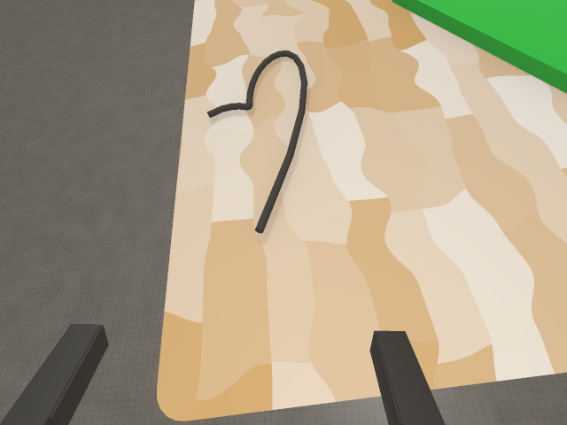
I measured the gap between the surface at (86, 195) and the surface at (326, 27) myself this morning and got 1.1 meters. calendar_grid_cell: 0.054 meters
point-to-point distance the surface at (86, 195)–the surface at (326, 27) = 1.1 meters.
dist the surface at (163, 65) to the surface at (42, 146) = 0.601 meters.
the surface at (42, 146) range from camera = 1.421 meters.
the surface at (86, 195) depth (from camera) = 1.243 meters.
